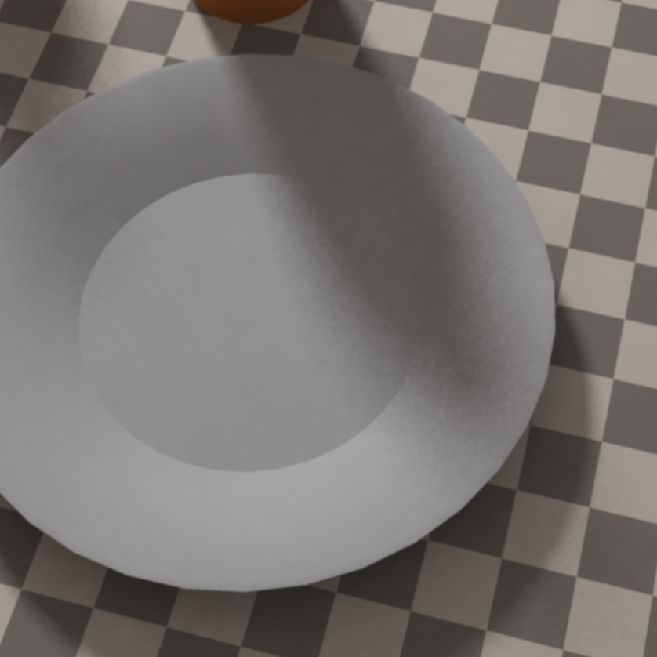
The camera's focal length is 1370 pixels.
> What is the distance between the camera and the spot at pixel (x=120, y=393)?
44.2 cm.
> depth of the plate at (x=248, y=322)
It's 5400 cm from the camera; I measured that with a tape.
That 5400 cm doesn't fit this picture. I'd estimate 45.3 cm.
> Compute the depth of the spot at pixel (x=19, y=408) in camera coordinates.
43 cm.
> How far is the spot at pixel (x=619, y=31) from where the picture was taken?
51.6 cm.
